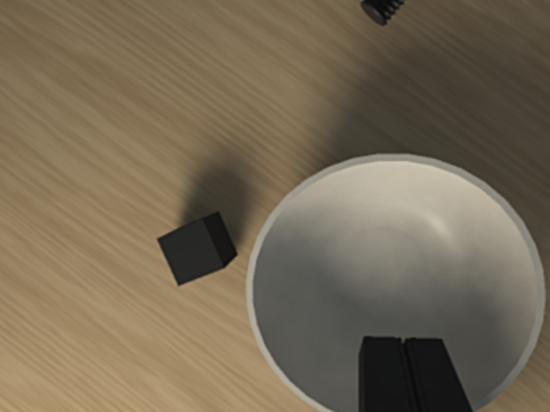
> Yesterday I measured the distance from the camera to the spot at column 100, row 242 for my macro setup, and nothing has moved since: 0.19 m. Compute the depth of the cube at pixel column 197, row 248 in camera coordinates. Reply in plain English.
0.161 m.
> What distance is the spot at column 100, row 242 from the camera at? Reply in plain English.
Based on your figure, 0.19 m.
